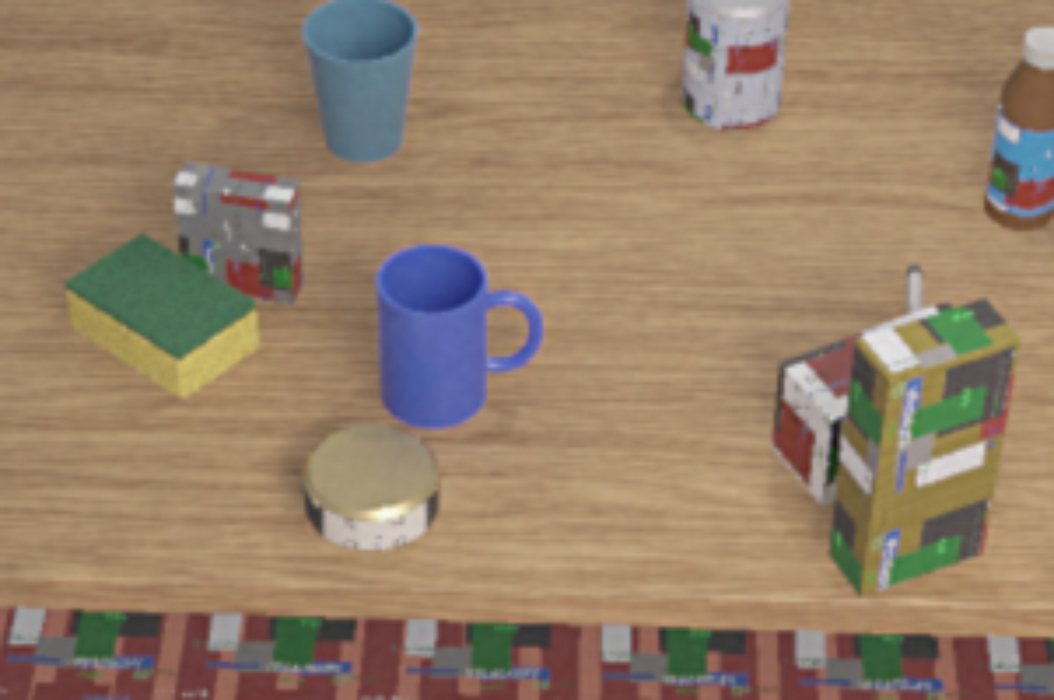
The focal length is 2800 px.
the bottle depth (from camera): 1.95 m.
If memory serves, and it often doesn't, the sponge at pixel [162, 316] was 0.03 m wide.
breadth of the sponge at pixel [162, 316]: 0.08 m.
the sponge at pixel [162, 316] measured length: 0.12 m.
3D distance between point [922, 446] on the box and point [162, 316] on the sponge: 0.52 m.
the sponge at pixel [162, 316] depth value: 1.84 m.
